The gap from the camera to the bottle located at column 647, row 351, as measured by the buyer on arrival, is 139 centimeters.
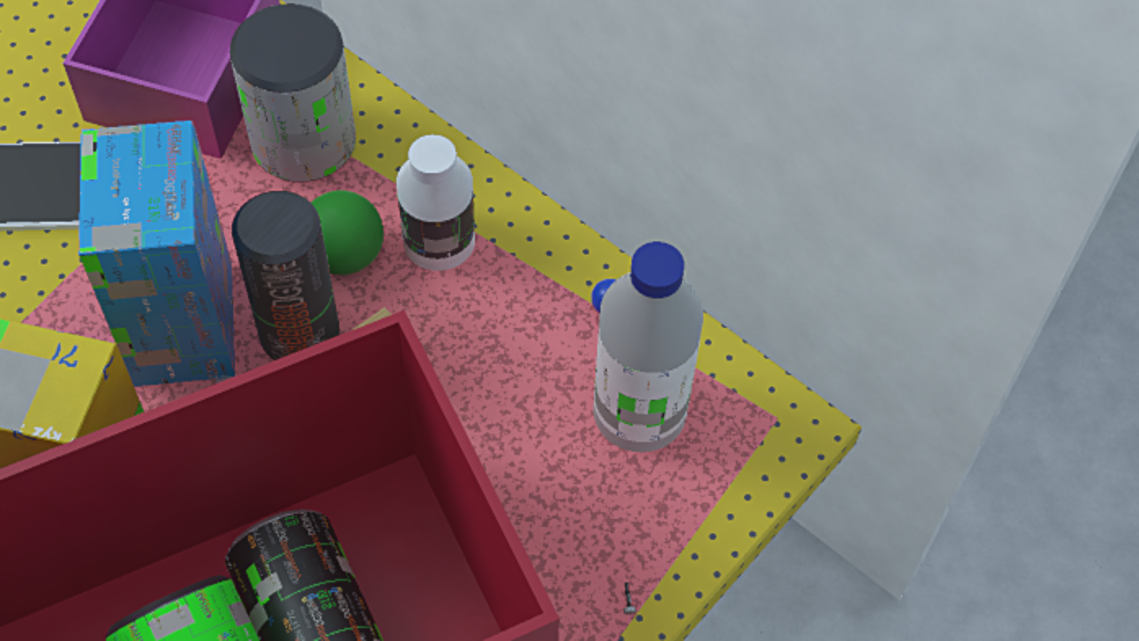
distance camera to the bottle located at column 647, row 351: 139 centimeters.
